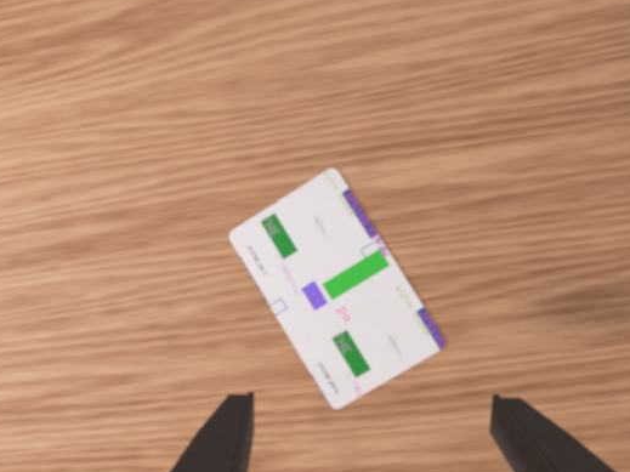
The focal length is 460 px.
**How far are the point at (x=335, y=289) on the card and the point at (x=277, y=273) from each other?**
25 millimetres

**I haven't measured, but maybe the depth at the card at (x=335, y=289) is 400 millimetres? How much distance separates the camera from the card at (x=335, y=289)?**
193 millimetres

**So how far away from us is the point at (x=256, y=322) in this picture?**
198 millimetres

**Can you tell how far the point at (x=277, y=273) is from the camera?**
195 millimetres

